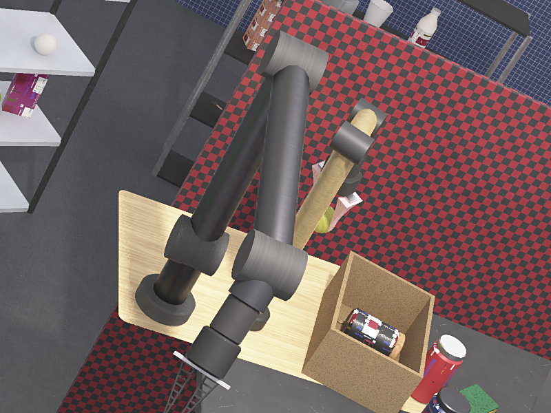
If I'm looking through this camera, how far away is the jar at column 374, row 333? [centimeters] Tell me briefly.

Around 284 cm.

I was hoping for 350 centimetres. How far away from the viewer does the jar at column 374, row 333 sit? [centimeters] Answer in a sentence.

It's roughly 284 cm from the lens.

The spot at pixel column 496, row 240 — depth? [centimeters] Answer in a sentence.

I'd say 342 cm.

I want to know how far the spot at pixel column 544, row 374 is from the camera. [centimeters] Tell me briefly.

316 cm from the camera.

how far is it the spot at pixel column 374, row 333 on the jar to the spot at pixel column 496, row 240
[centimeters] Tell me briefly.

69 cm

